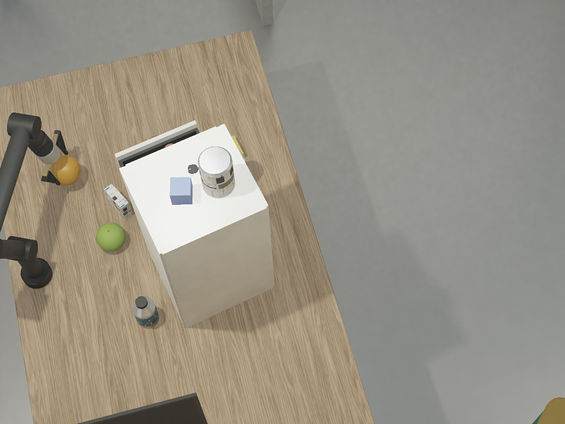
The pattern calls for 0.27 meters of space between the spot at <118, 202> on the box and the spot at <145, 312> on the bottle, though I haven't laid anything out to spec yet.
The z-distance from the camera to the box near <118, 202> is 2.59 meters.
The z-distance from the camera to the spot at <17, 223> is 2.65 meters.
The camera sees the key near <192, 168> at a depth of 2.17 meters.
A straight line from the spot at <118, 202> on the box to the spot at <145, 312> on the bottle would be 0.33 meters long.
